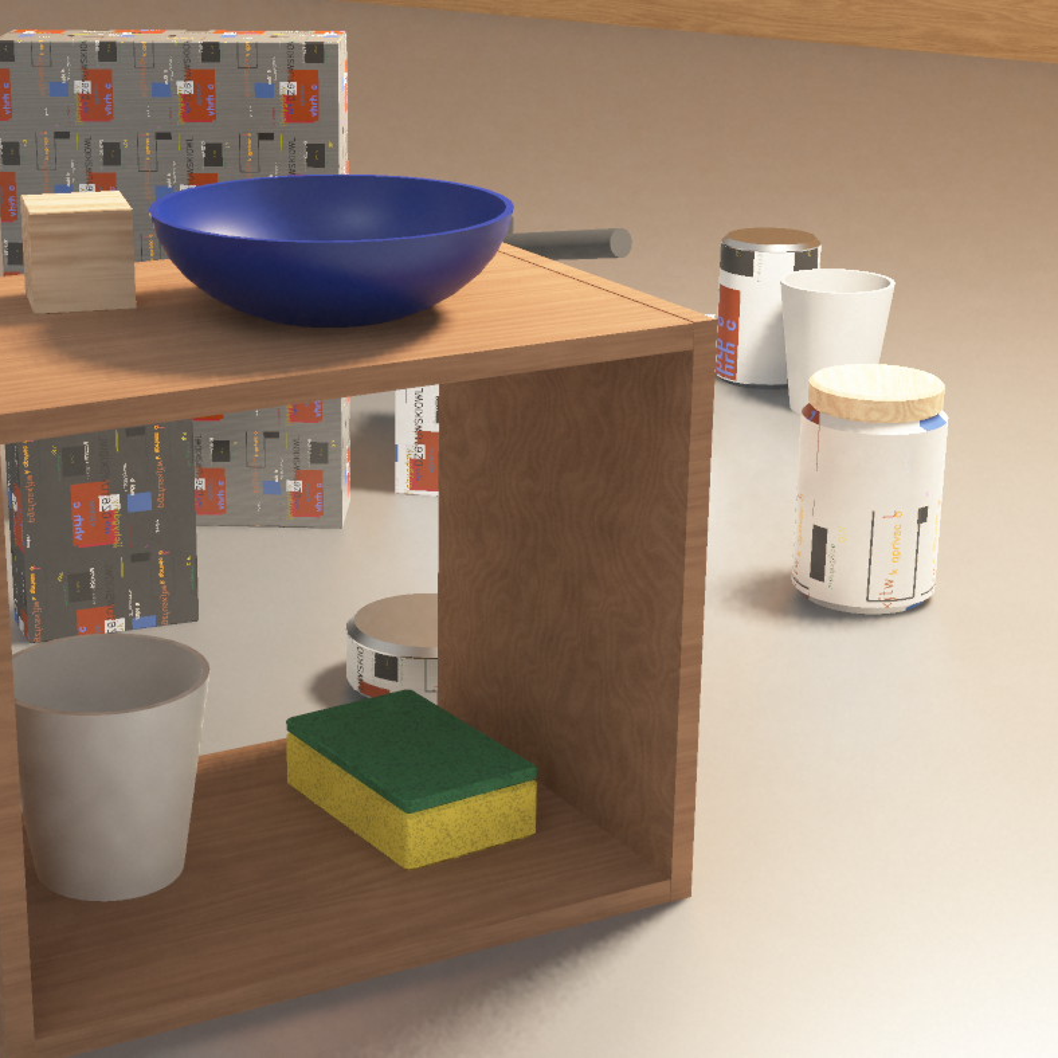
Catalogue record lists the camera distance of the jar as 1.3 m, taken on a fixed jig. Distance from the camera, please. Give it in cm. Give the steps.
Depth: about 130.0 cm (from the question)
There's nothing to calculate: the depth is 130.0 cm.
